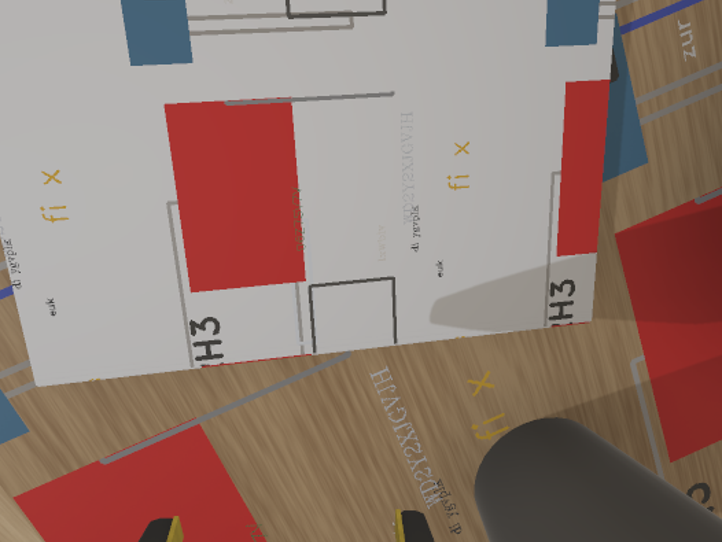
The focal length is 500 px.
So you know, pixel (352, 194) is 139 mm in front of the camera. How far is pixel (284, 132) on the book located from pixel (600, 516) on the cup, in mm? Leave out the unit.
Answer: 129
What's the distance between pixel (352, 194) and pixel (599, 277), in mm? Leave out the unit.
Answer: 91
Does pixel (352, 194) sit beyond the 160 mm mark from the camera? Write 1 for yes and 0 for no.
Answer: 0
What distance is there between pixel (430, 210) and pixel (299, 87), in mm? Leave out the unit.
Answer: 50
